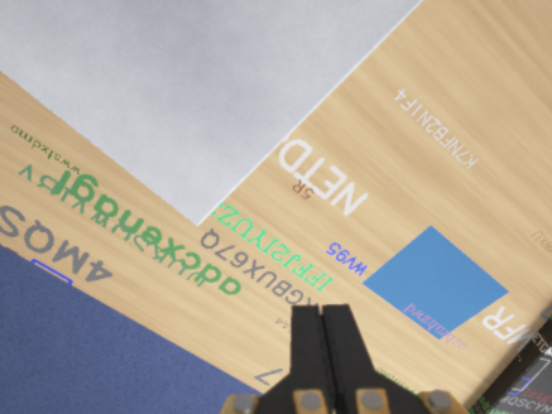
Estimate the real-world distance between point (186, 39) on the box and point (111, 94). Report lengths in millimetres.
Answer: 31 mm
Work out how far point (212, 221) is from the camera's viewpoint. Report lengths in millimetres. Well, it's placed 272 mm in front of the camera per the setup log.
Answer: 272 mm
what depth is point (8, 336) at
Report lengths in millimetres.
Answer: 1451 mm
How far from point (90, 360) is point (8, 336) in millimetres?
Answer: 315 mm
